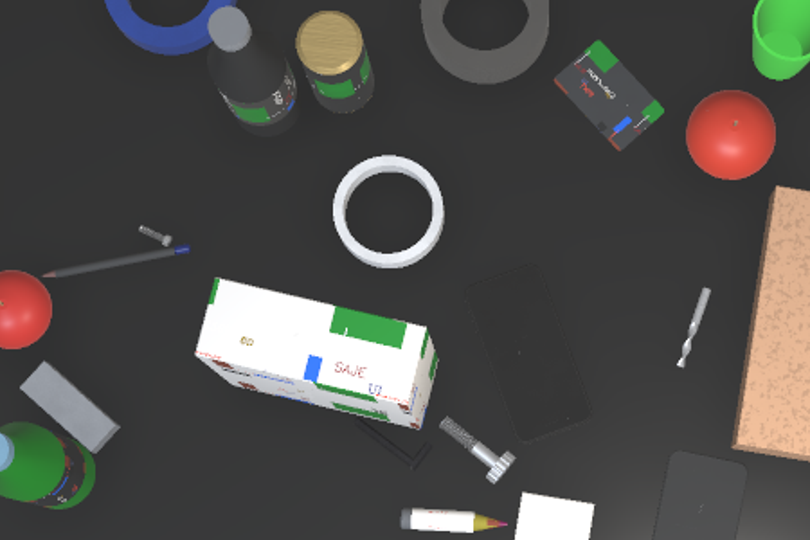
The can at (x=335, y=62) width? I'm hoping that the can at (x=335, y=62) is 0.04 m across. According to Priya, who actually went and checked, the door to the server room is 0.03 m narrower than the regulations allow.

0.05 m

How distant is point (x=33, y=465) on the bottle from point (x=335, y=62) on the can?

0.39 m

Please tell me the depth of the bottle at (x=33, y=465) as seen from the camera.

1.57 m

